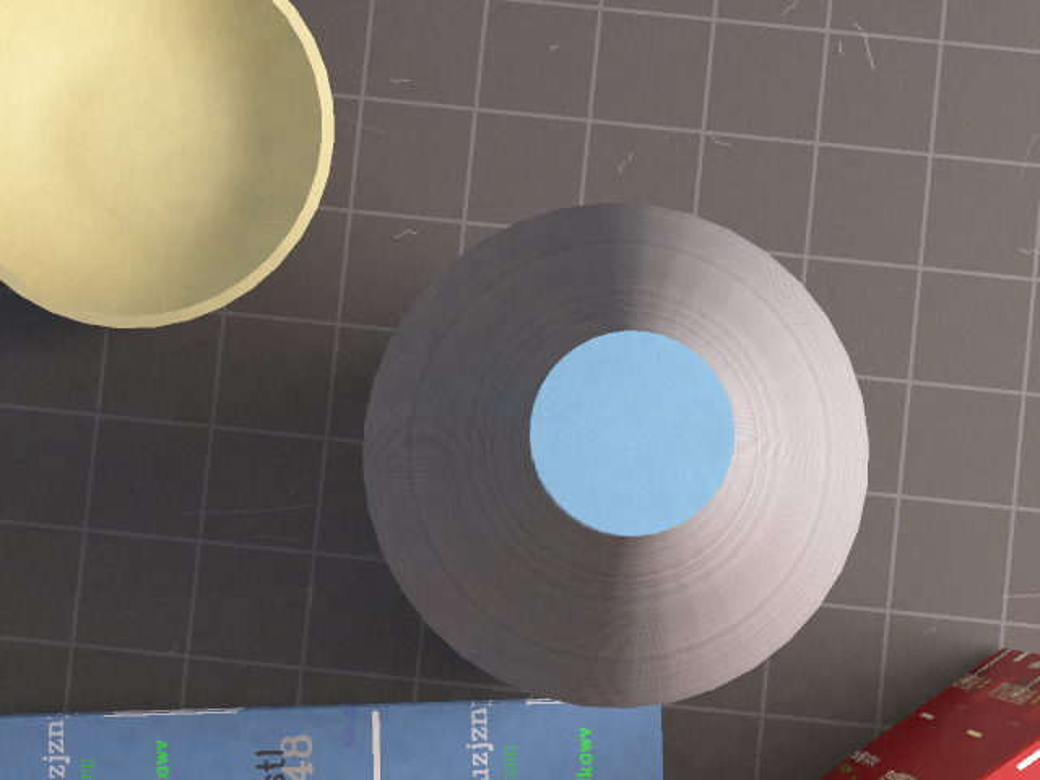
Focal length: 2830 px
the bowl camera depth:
29 inches.
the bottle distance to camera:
16 inches.
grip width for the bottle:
3 inches.
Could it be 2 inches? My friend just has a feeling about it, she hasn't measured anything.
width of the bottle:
3 inches.
